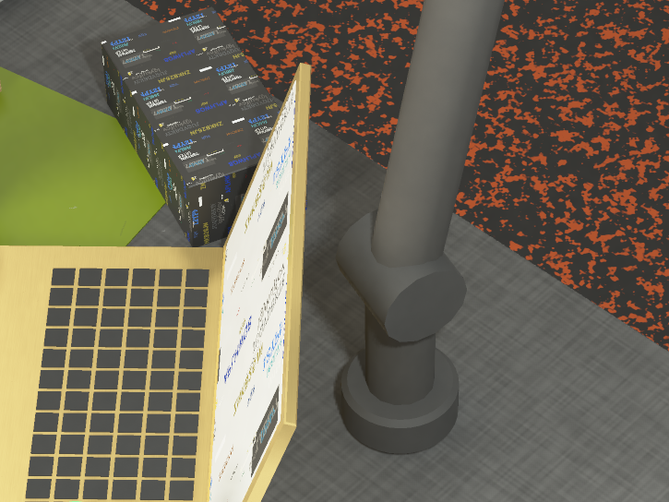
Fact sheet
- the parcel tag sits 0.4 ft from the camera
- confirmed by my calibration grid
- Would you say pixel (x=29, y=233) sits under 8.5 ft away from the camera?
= Yes.
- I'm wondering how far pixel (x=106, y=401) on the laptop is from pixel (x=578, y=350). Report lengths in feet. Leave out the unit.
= 1.1
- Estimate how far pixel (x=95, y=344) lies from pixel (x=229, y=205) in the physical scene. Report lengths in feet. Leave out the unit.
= 0.5
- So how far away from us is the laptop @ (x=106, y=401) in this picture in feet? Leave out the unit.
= 6.3
